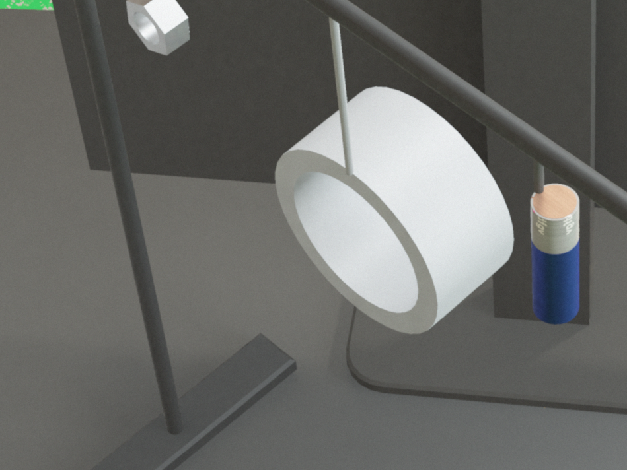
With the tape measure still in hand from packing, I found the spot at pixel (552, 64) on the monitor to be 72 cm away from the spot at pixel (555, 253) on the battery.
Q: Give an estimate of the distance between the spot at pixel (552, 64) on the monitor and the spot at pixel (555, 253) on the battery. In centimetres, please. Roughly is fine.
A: 72 cm
